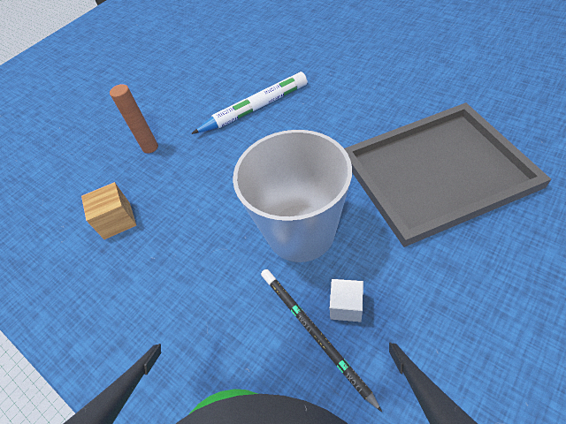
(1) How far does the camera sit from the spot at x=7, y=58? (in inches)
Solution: Roughly 82.7in
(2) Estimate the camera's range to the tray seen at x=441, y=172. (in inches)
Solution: Roughly 14.1in
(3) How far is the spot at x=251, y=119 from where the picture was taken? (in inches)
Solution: Roughly 17.2in
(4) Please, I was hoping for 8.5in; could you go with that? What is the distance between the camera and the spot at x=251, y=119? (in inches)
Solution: Roughly 17.2in
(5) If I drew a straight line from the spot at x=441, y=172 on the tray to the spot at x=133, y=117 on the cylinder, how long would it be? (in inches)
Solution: Roughly 11.8in
